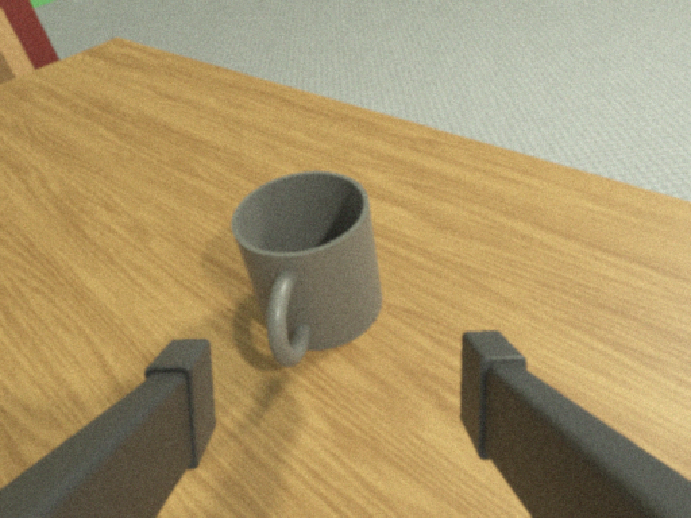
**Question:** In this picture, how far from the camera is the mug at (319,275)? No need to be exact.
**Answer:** 0.28 metres.

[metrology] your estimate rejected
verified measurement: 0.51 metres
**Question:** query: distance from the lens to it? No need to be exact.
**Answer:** 0.51 metres.

